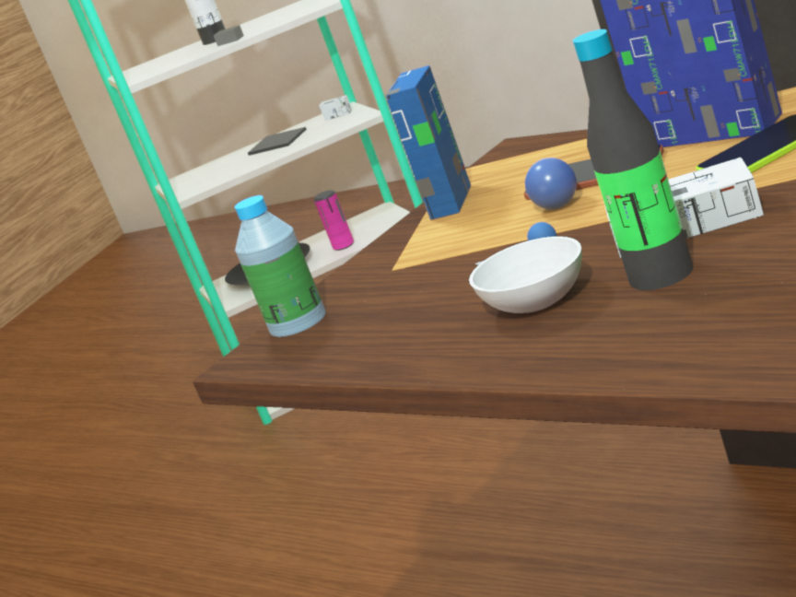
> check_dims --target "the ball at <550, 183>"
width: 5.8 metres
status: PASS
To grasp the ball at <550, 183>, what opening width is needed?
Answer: It looks closer to 0.05 metres, so I'd double-check that 5.8 metres.
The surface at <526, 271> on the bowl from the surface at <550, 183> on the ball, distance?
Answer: 0.17 metres
